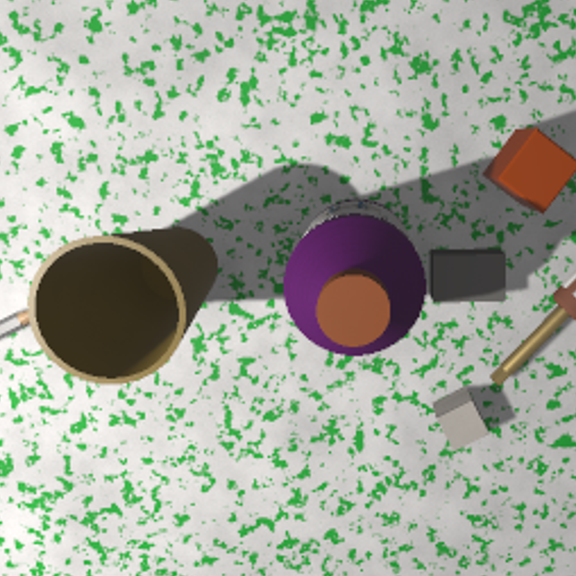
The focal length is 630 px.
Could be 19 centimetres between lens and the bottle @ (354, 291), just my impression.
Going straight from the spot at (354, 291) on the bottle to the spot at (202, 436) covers 22 centimetres.
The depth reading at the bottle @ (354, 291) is 25 centimetres.
